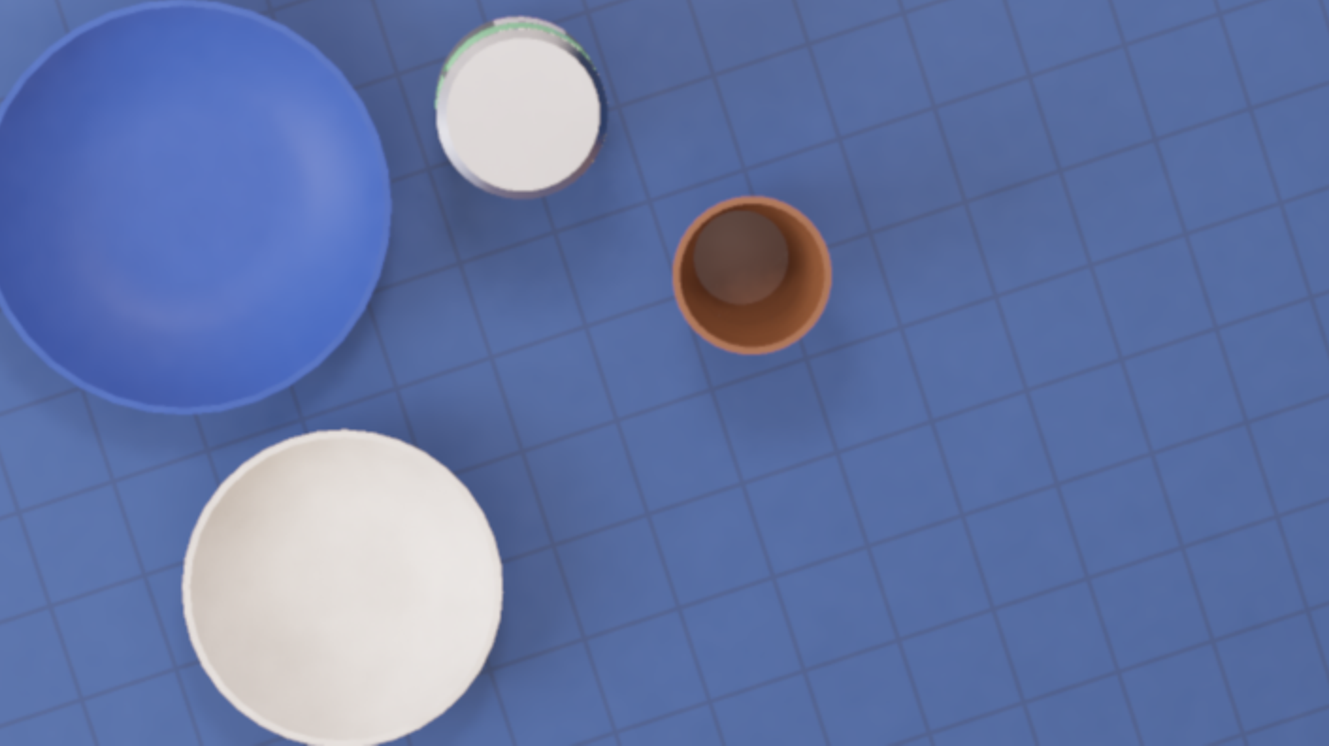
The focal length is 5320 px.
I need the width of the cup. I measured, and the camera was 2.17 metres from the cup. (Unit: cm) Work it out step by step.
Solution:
Distance from the camera = 217.0 cm (from the question)
Edge pixels: (673, 275), (830, 275)
Apparent span = 830 - 673 = 157 px
True span = distance from the camera * apparent span / focal length = 217.0 * 157 / 5320 = 6.4 cm
